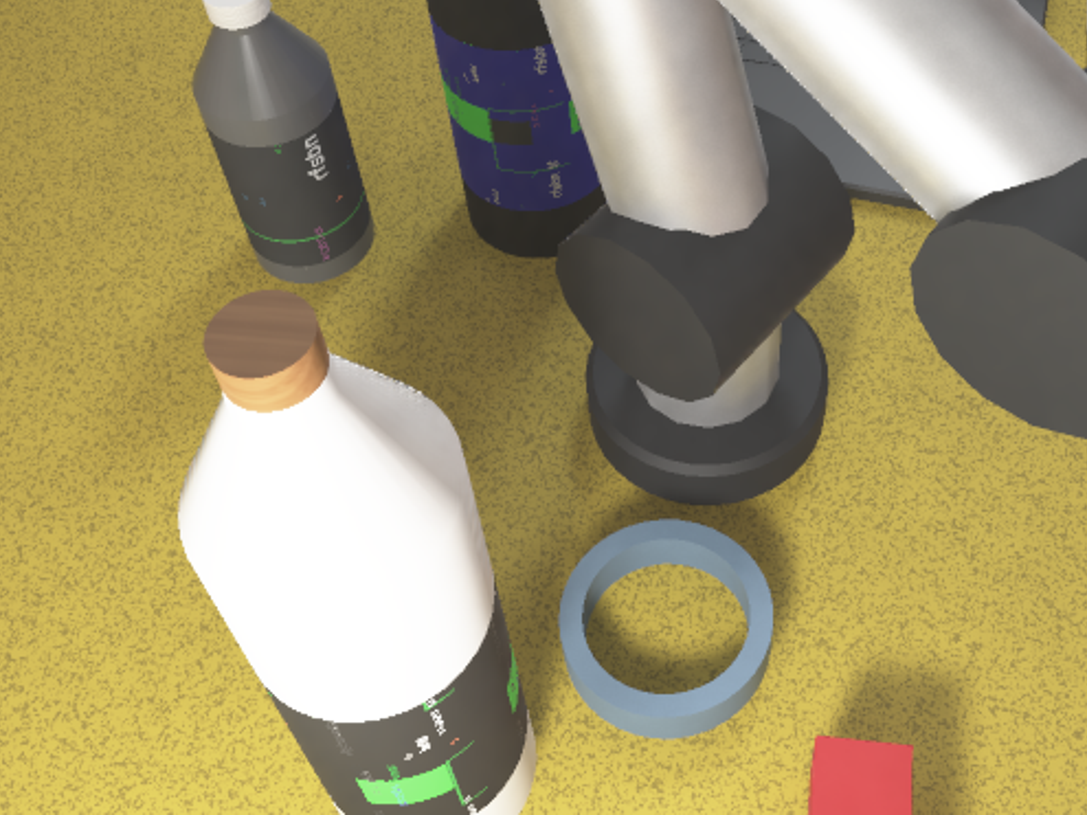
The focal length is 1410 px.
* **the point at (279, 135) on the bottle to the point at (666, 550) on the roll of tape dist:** 281mm
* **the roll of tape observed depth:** 668mm
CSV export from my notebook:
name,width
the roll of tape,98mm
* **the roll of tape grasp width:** 98mm
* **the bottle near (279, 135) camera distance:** 731mm
